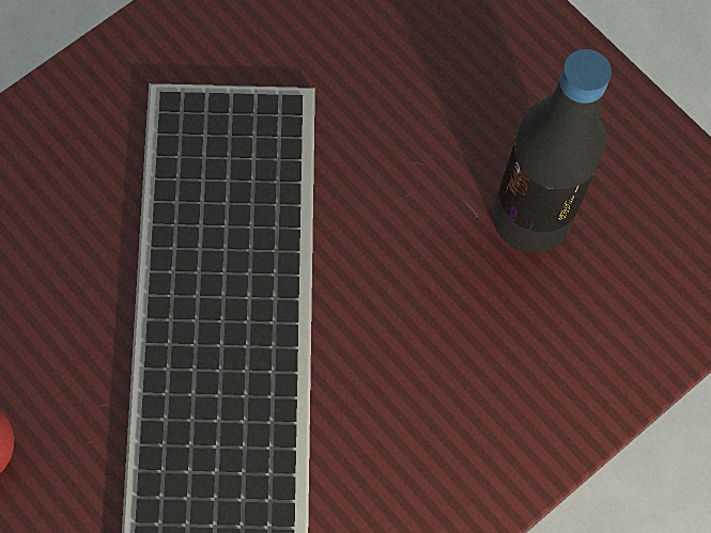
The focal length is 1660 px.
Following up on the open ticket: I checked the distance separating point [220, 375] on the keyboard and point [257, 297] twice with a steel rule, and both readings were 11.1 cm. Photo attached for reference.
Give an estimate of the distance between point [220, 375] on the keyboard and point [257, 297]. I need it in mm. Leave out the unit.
111
